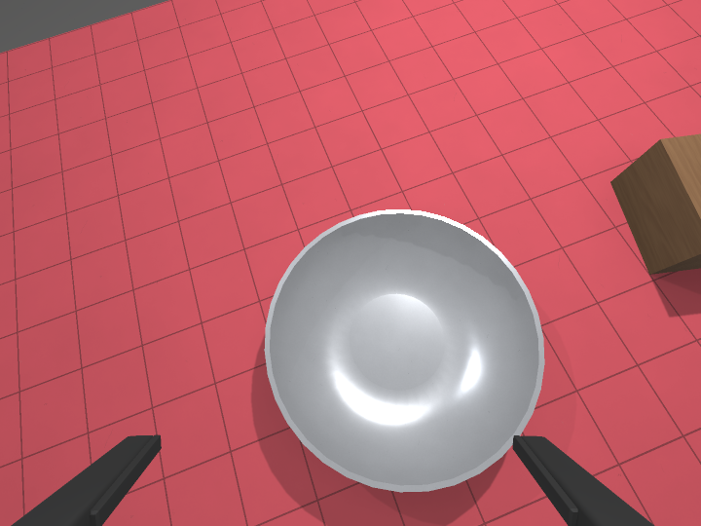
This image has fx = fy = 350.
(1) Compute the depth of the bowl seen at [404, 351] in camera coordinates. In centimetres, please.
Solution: 23.6
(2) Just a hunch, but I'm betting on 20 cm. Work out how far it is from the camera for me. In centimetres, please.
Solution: 23.6
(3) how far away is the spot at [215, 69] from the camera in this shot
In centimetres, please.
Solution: 33.8
